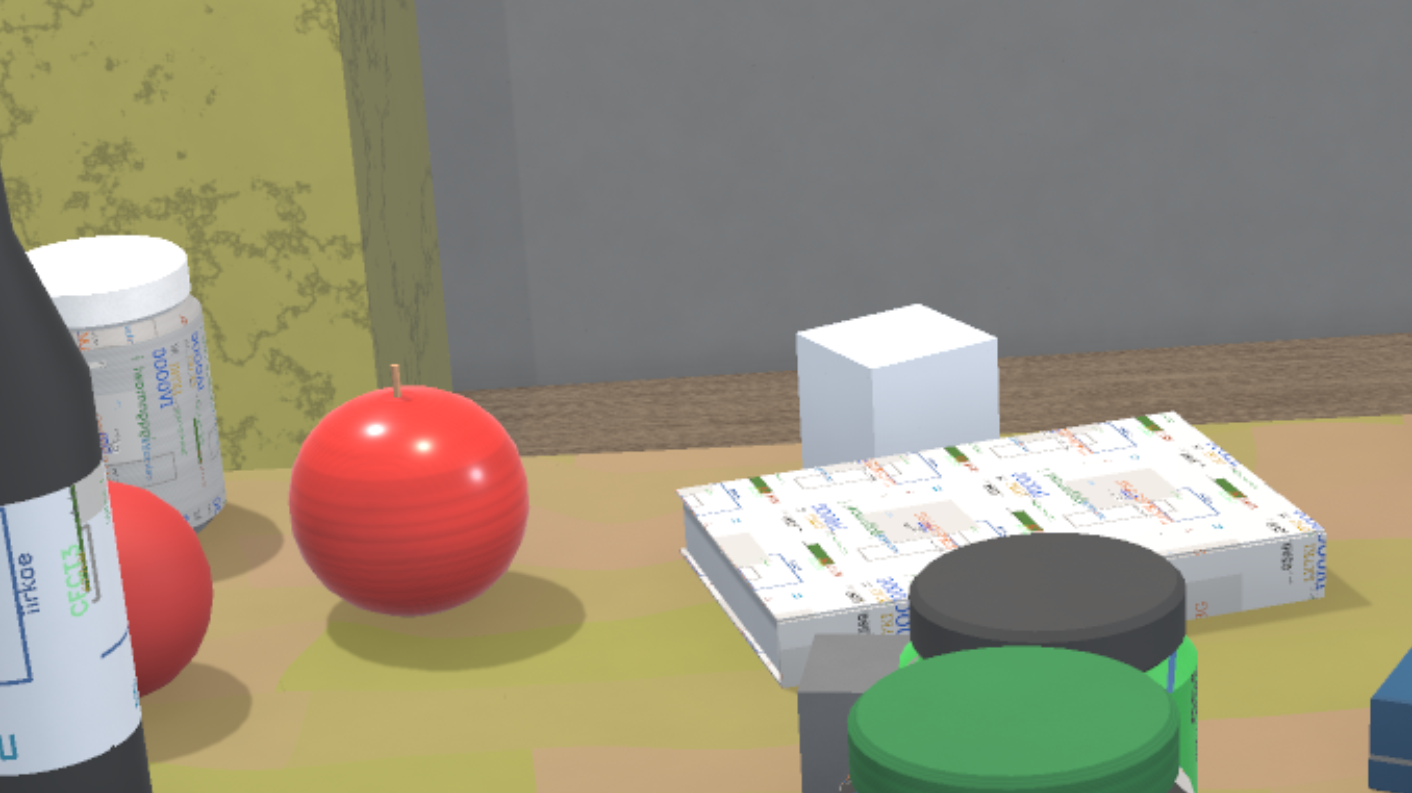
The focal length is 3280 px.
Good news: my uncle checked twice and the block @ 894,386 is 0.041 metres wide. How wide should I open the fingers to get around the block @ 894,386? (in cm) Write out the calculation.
True span ~ 4.1 cm (given)
So the width is 4.1 cm.
